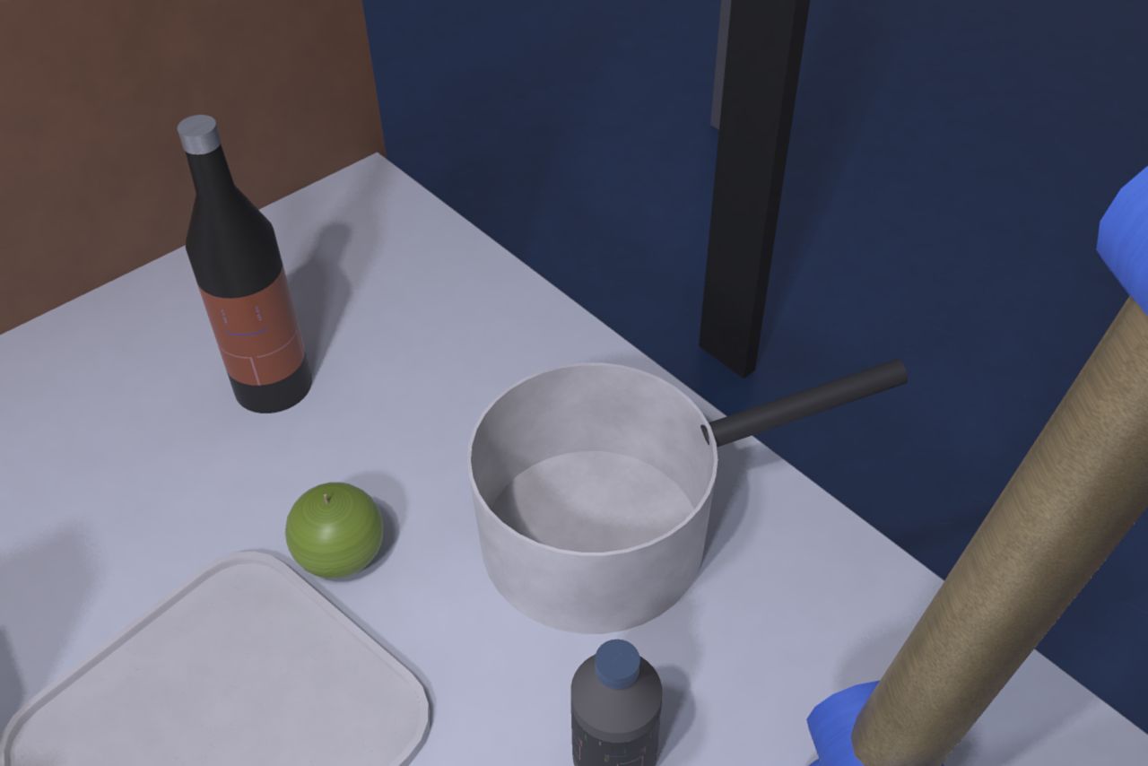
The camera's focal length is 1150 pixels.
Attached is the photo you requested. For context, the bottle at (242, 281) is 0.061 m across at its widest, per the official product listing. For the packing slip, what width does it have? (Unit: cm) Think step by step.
Physical size ≈ 6.1 cm (from the question)
There's nothing to calculate: the width is 6.1 cm.
